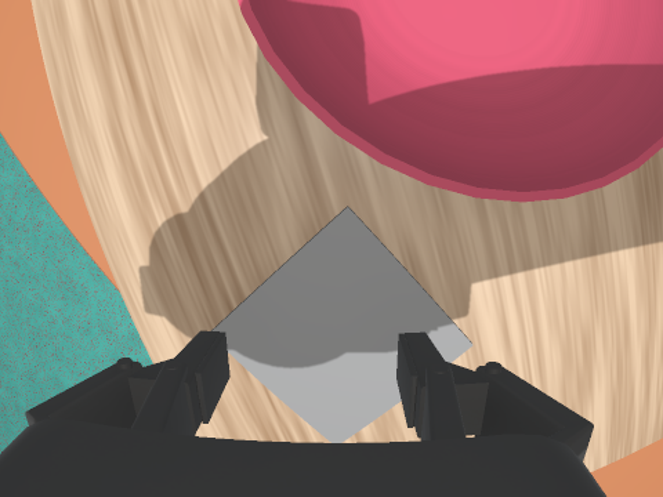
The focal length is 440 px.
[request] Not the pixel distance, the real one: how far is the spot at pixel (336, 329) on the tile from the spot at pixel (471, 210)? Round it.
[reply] approx 3 inches
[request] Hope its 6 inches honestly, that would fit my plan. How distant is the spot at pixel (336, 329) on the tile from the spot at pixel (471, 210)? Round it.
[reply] Looks like 3 inches.
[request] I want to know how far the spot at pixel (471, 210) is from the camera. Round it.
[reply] About 7 inches.
